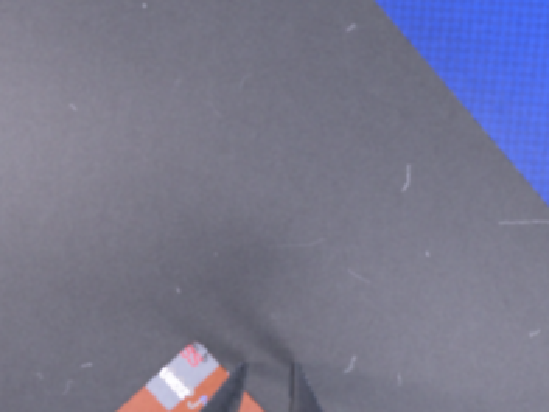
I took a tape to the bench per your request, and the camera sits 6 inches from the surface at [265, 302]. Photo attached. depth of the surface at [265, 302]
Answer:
6 inches
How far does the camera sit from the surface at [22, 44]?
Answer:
6.5 inches
